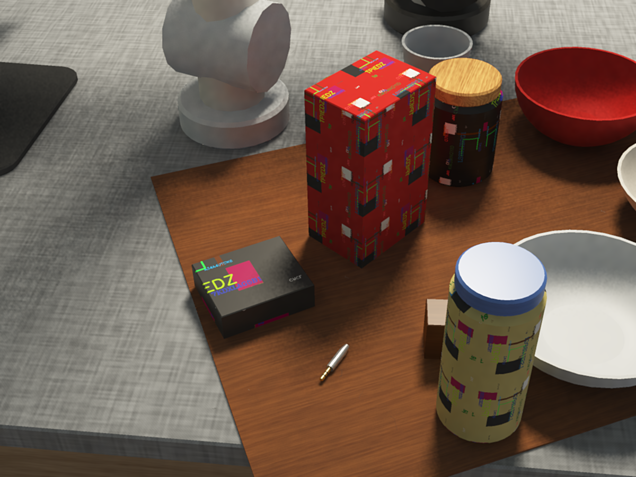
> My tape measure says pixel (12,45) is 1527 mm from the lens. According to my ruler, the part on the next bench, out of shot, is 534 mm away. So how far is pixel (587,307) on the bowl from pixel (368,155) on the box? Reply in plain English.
In the real scene, pixel (587,307) on the bowl and pixel (368,155) on the box are separated by 311 mm, point to point.
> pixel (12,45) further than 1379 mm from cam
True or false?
True.
